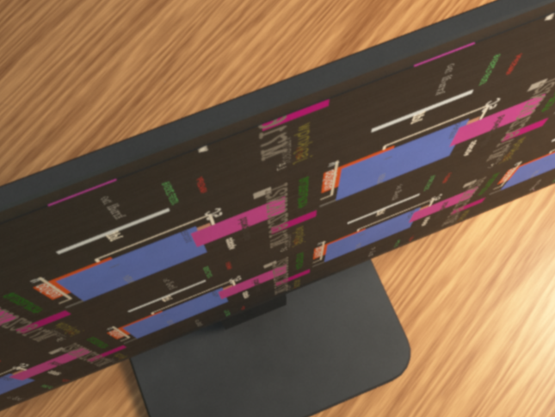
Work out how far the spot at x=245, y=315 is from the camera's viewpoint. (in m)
About 0.599 metres from the camera.
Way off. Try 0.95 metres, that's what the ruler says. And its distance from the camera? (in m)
The depth is 0.95 metres.
